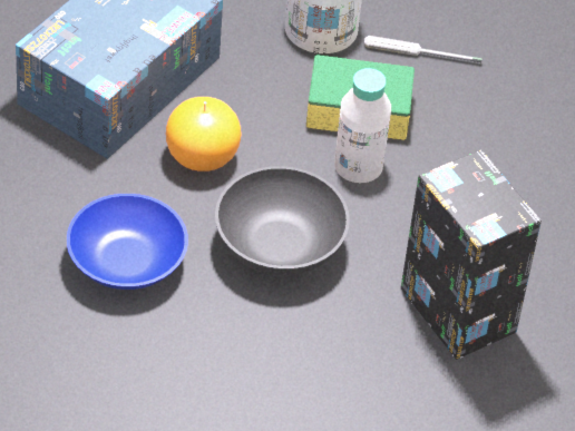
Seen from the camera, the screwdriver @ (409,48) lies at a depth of 2.3 m.
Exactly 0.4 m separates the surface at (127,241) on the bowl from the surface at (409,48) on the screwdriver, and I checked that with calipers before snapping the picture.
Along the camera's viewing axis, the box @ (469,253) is 2.1 m out.
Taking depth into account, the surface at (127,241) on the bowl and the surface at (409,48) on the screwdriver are 0.4 m apart.
